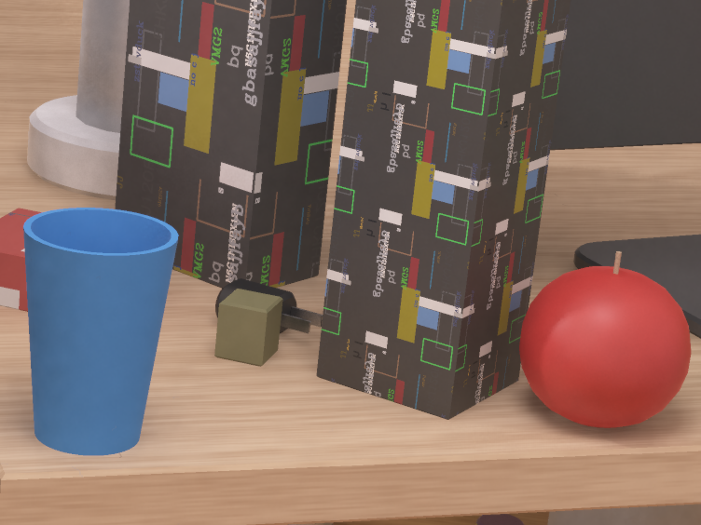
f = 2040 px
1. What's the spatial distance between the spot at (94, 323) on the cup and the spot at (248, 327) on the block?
Roughly 0.152 m.
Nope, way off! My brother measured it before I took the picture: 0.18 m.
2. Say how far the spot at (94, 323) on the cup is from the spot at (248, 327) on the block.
0.18 m.
